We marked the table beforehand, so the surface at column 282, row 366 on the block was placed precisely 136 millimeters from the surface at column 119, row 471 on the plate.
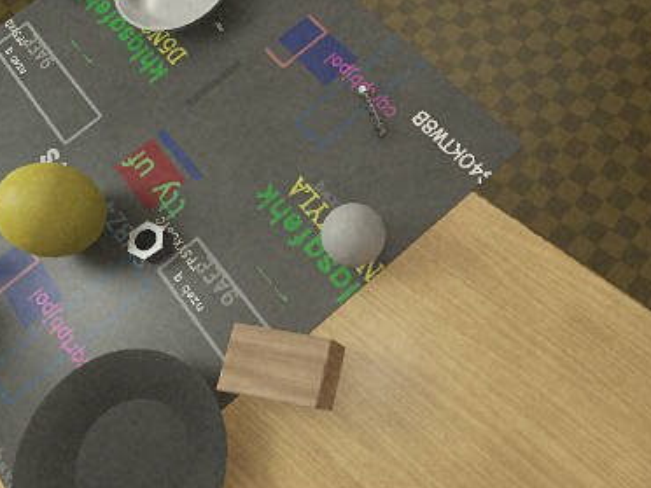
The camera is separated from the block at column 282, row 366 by 321 millimeters.
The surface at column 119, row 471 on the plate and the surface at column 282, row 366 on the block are 136 millimeters apart.
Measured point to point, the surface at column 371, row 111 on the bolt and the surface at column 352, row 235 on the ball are 118 millimeters apart.
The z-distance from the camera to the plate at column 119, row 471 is 362 millimeters.
